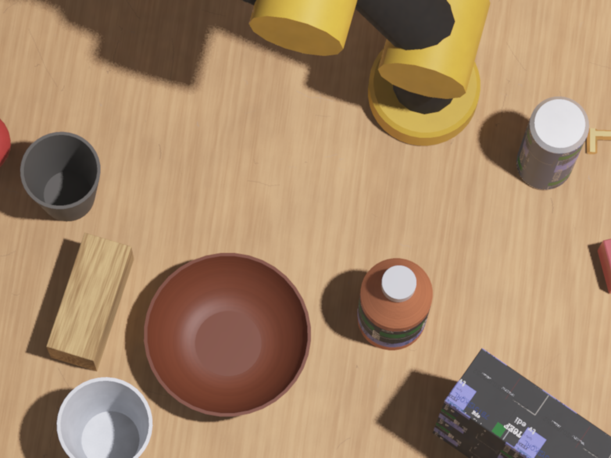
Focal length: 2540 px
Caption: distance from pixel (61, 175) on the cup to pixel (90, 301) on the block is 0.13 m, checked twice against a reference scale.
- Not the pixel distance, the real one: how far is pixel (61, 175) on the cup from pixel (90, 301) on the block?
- You said it's 0.13 m.
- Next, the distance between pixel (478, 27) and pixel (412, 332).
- It comes to 0.26 m.
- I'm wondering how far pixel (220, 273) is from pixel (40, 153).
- I get 0.18 m.
